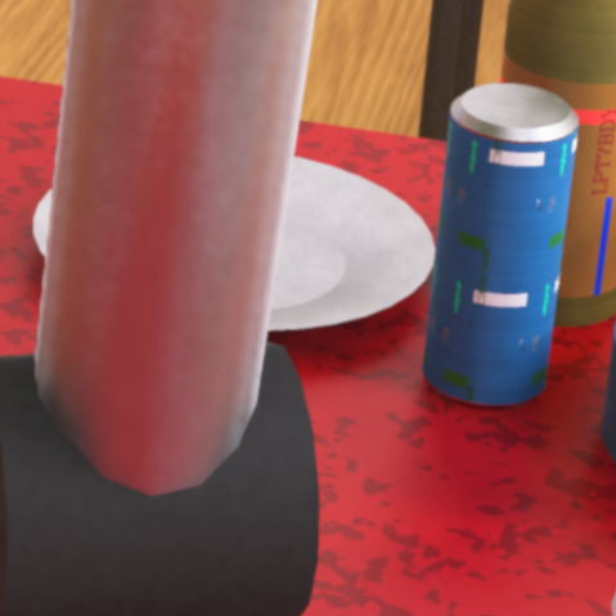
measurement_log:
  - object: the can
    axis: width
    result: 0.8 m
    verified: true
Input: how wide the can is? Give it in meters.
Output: 0.8 m can't be right. It looks like about 0.05 m.
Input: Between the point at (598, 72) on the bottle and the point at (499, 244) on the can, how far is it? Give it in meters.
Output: approximately 0.11 m
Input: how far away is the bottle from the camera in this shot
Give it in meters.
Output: approximately 1.54 m
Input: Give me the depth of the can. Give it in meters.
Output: approximately 1.49 m
